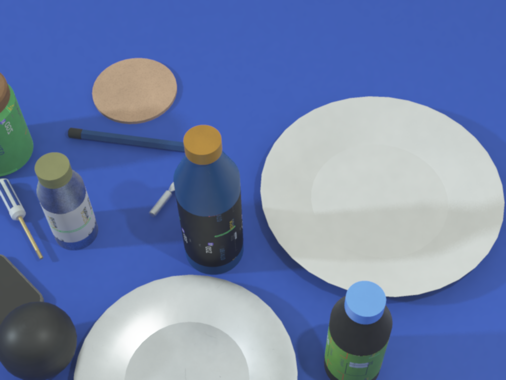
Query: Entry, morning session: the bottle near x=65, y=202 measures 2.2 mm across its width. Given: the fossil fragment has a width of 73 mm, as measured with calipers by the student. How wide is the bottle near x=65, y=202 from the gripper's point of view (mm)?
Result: Roughly 41 mm. The 2.2 mm figure must have the wrong number or unit.
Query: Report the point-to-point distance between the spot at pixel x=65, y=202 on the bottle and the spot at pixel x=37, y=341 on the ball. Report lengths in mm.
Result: 126 mm
